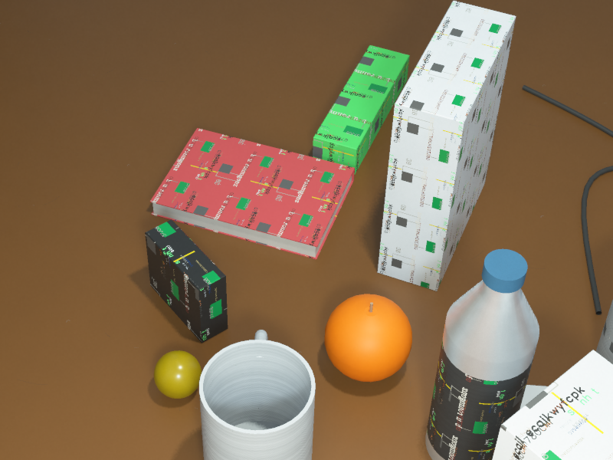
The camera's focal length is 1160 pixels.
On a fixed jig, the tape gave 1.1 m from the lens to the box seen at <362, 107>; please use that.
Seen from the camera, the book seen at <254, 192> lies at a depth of 1.038 m.
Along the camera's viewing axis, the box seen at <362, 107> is 1.1 m out.
